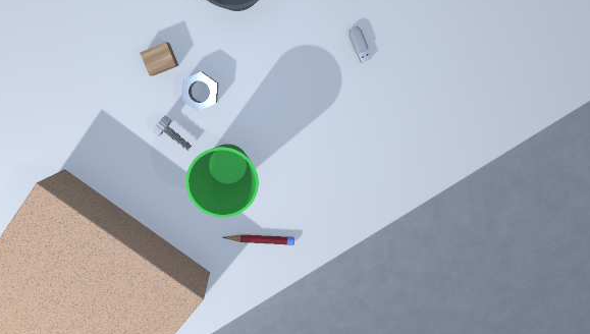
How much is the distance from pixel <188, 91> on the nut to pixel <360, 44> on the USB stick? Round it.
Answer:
20cm
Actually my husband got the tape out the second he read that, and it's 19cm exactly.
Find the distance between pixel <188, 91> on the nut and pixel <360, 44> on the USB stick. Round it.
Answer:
19cm
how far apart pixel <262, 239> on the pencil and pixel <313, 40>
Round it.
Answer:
24cm
